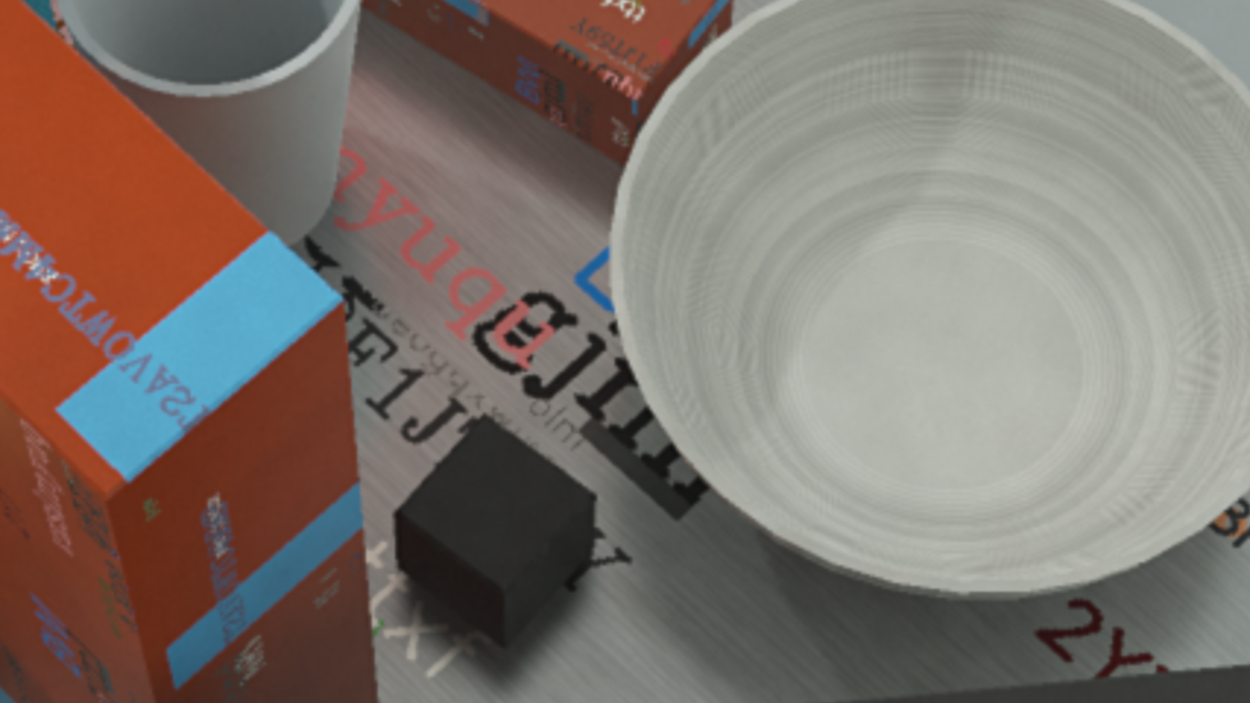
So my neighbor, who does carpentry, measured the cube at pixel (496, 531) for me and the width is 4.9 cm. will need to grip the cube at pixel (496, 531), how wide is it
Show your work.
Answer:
True size = 4.9 cm (given)
No estimate is needed, so the answer is 4.9 cm.
